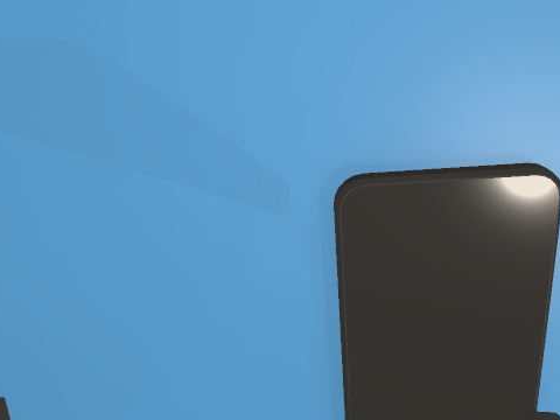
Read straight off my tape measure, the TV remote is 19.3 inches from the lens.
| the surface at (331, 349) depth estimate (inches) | 7.3 |
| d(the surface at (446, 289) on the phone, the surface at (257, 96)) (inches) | 3.4 |
